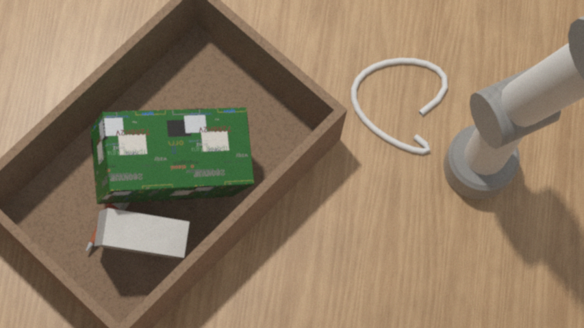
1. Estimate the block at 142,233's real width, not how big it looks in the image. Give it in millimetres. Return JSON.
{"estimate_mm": 34}
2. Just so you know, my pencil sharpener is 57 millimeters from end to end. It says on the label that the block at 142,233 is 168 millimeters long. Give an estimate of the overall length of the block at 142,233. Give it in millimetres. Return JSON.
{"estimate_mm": 168}
